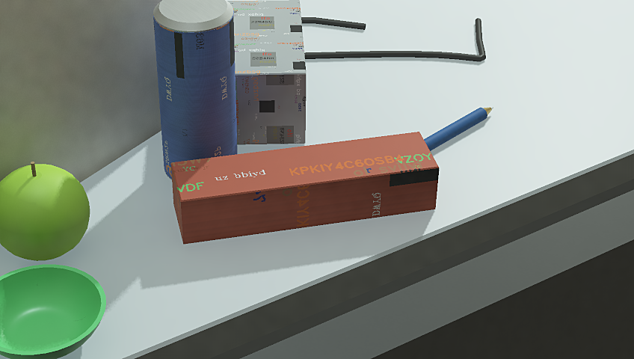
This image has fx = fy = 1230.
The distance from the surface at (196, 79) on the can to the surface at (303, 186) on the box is 10 cm.
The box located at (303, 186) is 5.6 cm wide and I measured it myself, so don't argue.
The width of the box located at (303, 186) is 5.6 cm.
